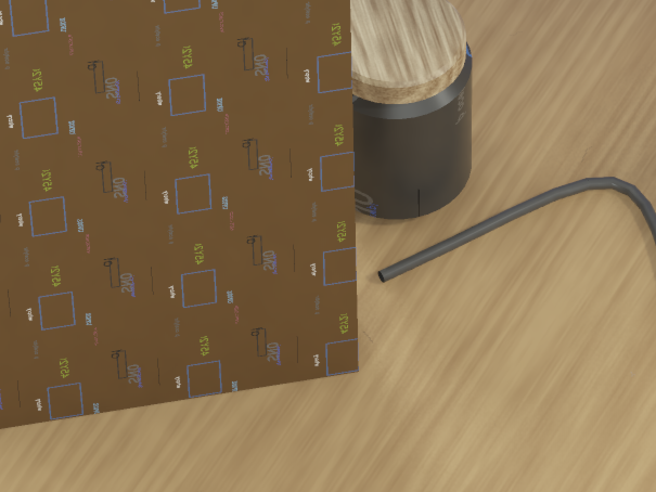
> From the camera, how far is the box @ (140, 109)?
2.14 m.
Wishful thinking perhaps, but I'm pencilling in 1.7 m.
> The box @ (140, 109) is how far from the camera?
2.14 m.
